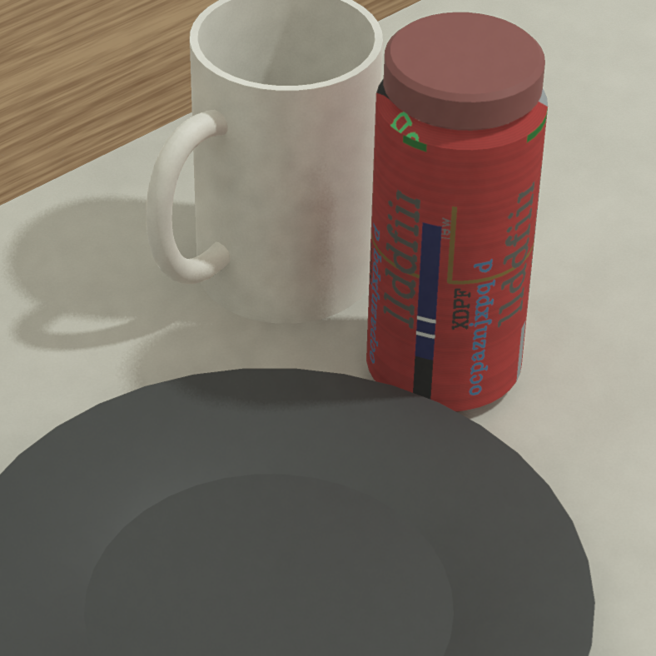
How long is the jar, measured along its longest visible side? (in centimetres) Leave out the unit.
14.7
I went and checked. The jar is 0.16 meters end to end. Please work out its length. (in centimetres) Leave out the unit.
16
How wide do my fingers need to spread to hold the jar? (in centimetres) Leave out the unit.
6.5
